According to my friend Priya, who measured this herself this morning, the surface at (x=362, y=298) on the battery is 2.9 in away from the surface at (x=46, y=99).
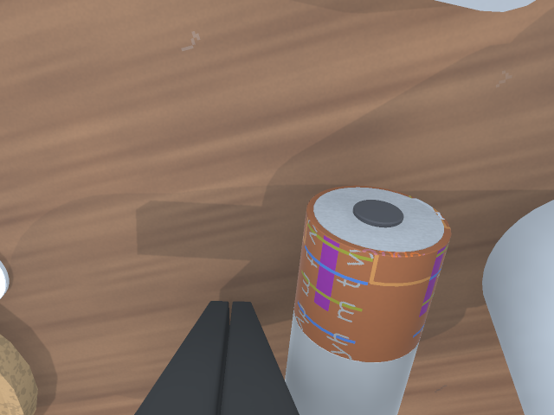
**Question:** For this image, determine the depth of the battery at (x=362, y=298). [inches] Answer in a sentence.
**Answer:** The range from the camera to the battery at (x=362, y=298) is 3.3 in.

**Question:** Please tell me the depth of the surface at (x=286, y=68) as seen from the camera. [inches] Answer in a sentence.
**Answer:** Seen from the camera, the surface at (x=286, y=68) lies at a depth of 3.6 in.

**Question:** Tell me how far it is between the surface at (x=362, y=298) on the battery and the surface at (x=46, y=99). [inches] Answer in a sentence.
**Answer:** The direct distance between the surface at (x=362, y=298) on the battery and the surface at (x=46, y=99) works out to 2.9 in.

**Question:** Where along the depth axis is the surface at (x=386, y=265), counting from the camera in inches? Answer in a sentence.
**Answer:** Relative to the camera, the surface at (x=386, y=265) sits at a depth of 3.2 in.

